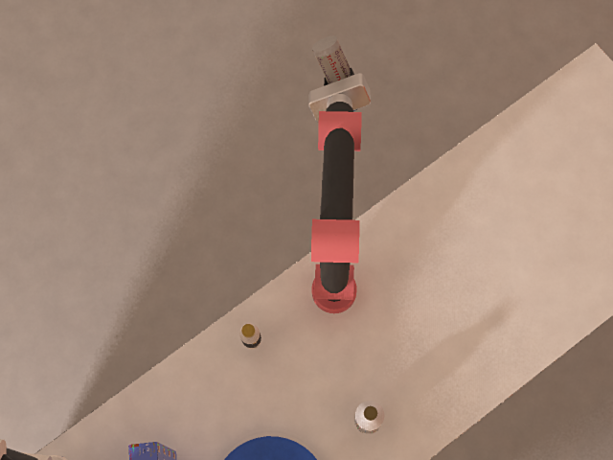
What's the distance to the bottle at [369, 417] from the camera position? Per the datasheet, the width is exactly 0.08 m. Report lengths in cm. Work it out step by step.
Real size = 8.0 cm, as given
Edge pixels: (354, 417), (383, 417)
Size in pixels = 383 - 354 = 29 px
Focal length ≈ 1050 px
Distance from the camera = focal length × real size / size in pixels = 1050 × 8.0 / 29 = 289.7 cm
